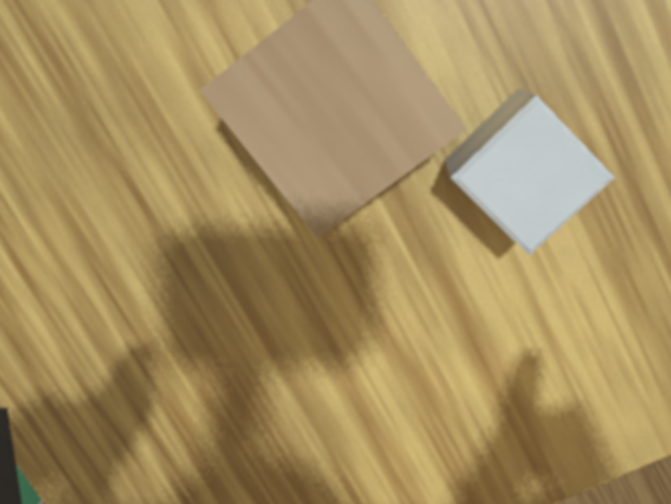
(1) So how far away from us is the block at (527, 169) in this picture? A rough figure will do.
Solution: 0.17 m
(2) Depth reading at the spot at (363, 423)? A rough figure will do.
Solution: 0.23 m
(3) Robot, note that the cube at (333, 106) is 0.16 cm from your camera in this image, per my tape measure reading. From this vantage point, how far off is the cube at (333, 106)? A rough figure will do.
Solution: I think there's been a mix-up: it looks like 0.16 m, not 0.16 cm.
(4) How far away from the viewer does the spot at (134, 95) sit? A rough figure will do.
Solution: 0.21 m
